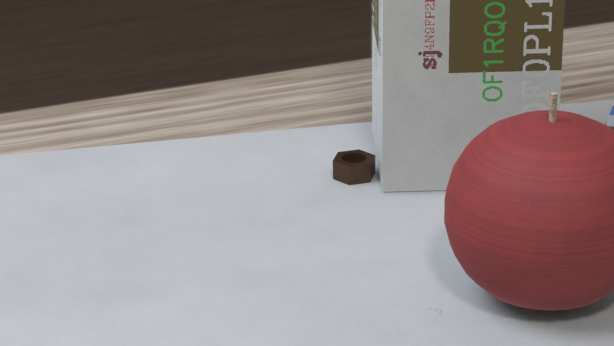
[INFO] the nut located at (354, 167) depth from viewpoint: 69.6 cm
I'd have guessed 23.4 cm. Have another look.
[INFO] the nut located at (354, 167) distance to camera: 69.6 cm
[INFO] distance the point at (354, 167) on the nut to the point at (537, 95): 8.1 cm
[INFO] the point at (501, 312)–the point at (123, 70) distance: 245.5 cm
